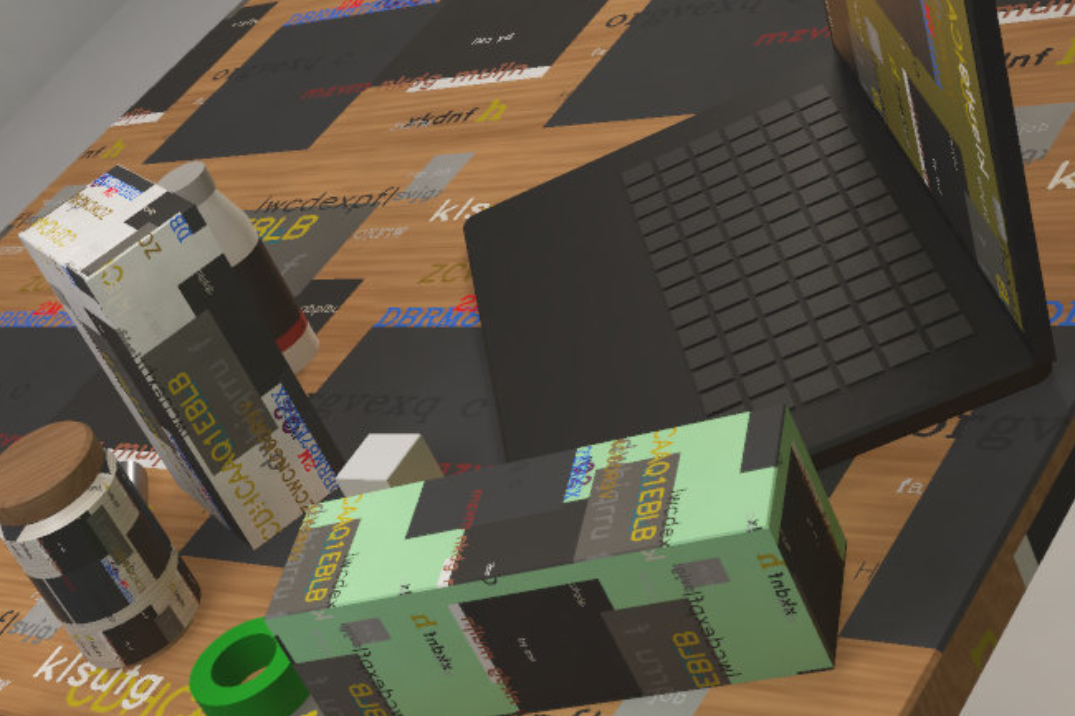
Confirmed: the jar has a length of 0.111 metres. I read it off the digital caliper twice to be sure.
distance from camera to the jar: 0.853 metres.
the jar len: 0.111 metres.
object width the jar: 0.059 metres.
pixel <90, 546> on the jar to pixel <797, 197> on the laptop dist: 0.357 metres.
